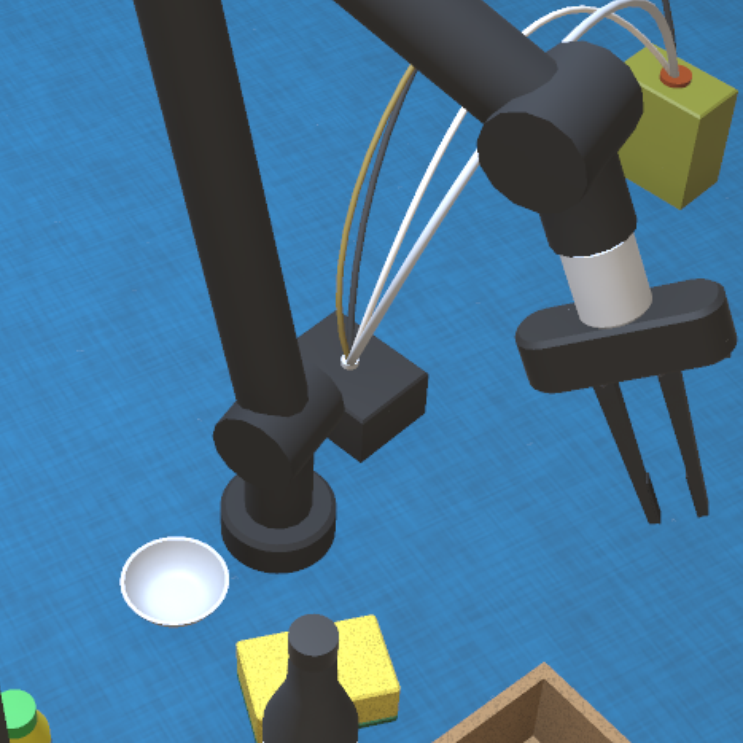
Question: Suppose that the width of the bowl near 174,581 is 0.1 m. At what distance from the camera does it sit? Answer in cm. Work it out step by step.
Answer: True size = 10.0 cm (given)
Endpoints: (121, 581), (228, 581)
Size in pixels = 228 - 121 = 107 px
Focal length ≈ 1900 px
Distance = focal length × true size / size in pixels = 1900 × 10.0 / 107 = 177.6 cm
